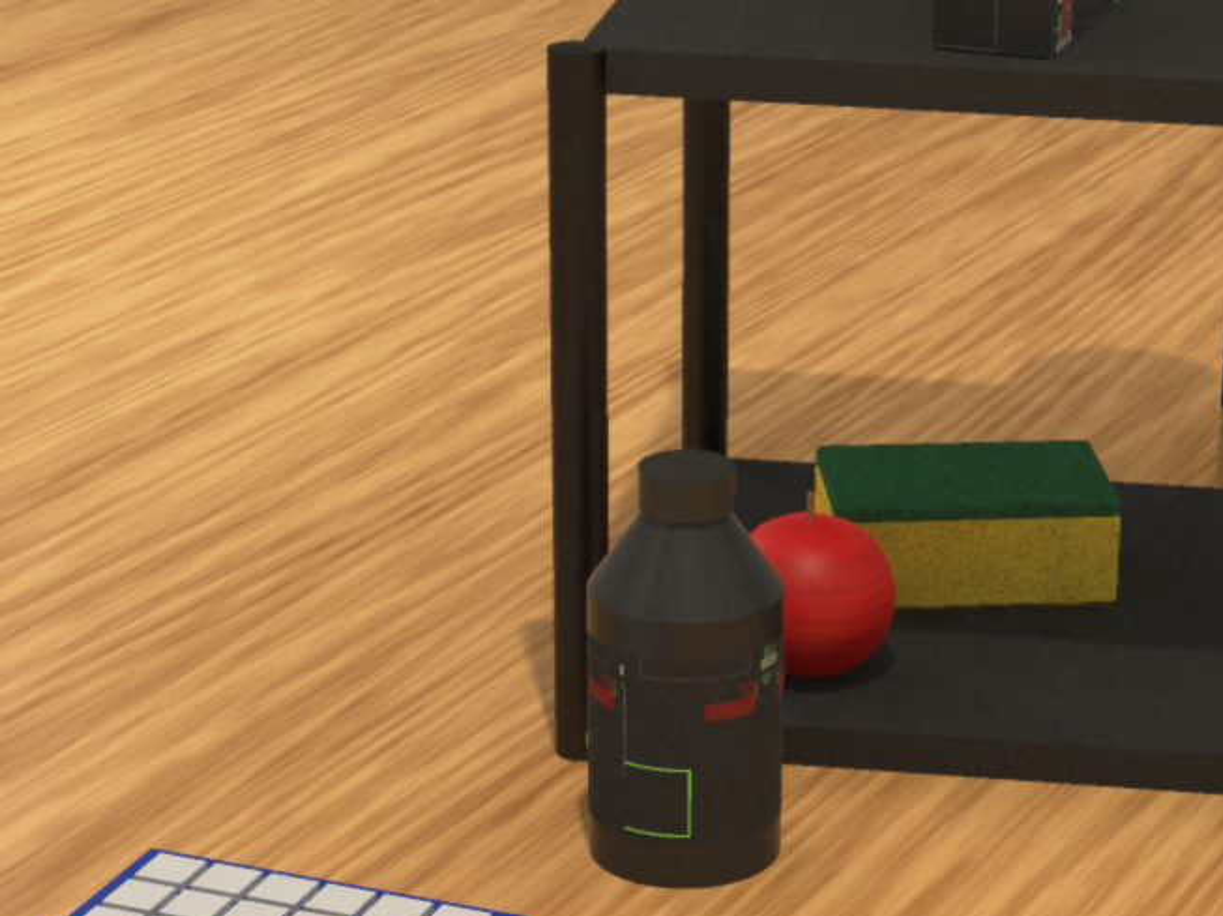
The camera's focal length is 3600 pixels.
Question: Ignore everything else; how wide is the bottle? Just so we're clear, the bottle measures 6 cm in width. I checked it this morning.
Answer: It's 6 cm, as stated.

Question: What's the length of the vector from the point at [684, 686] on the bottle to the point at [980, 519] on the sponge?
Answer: Straight line: 22.4 cm.

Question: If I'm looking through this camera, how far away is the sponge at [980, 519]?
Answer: It's 129.2 cm away.

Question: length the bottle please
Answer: 13.7 cm.

